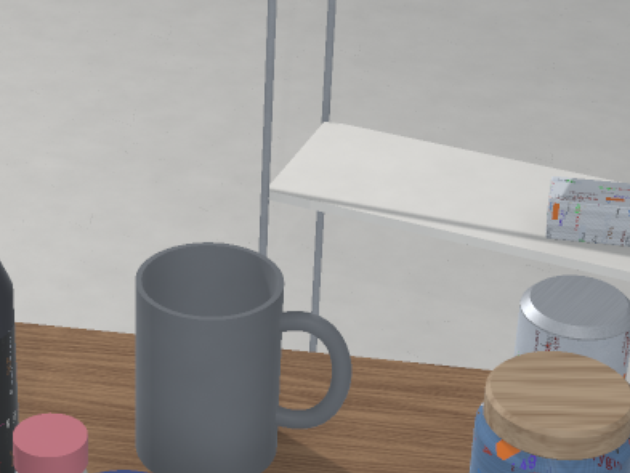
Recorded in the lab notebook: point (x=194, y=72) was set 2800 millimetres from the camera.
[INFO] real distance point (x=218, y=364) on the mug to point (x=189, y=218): 1499 millimetres
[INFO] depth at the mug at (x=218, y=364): 948 millimetres
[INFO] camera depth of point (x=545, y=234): 1806 millimetres
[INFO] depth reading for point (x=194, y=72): 2800 millimetres
